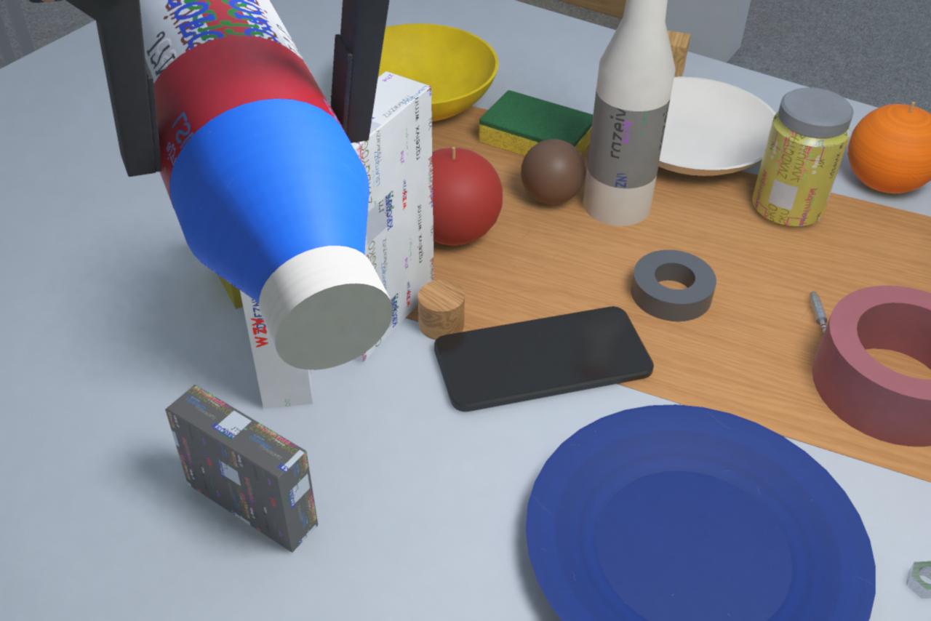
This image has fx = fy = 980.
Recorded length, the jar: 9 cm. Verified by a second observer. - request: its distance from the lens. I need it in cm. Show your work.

Physical span ≈ 9.0 cm, as given
Opposite edges: (779, 224), (823, 89)
Span in pixels = √((823 - 779)² + (224 - 89)²) = 142 px
Depth = focal length × physical span / span in pixels = 980 × 9.0 / 142 = 62.1 cm
